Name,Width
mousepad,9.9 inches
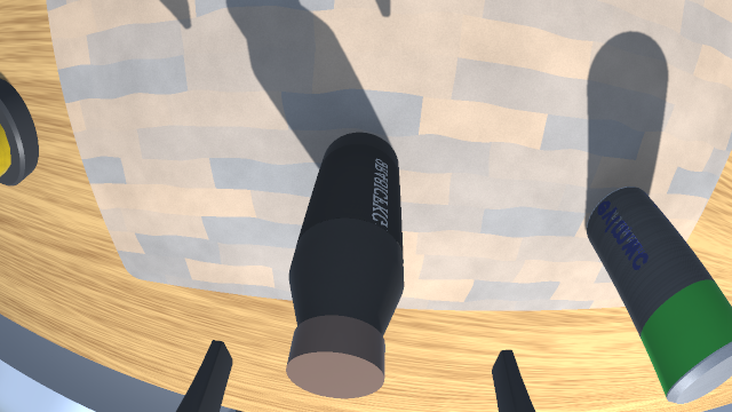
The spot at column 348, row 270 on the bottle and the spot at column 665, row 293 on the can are 6 inches apart.
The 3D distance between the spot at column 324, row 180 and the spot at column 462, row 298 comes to 6 inches.
